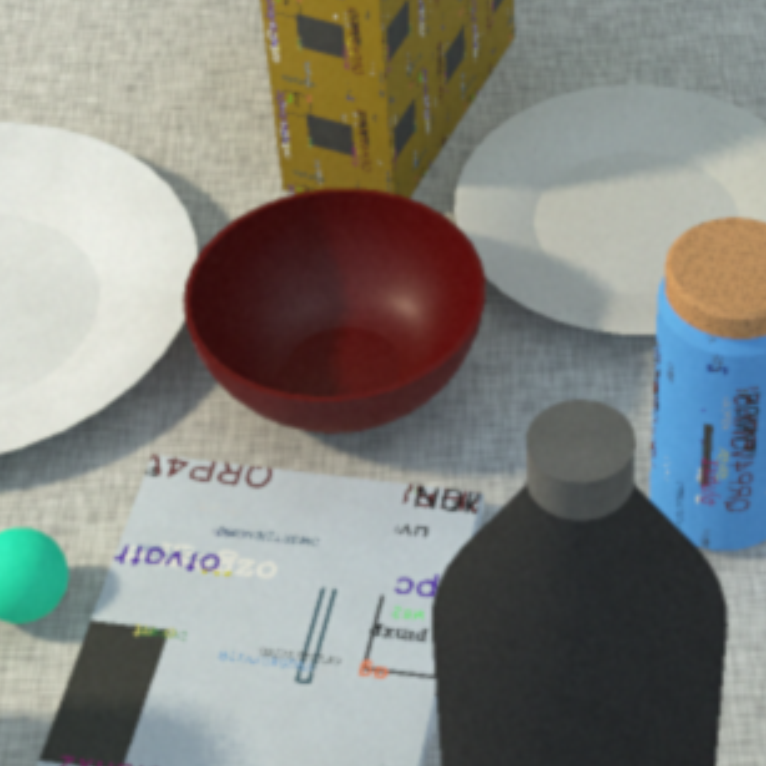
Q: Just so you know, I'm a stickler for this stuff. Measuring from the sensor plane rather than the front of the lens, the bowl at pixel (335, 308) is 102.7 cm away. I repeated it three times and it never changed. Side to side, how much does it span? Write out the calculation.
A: Depth = 102.7 cm (from the question)
Edge pixels: (185, 310), (482, 310)
Span in the image = 482 - 185 = 297 px
Focal length ≈ 2270 px
Actual span = depth * span in the image / focal length = 102.7 * 297 / 2270 = 13.4 cm
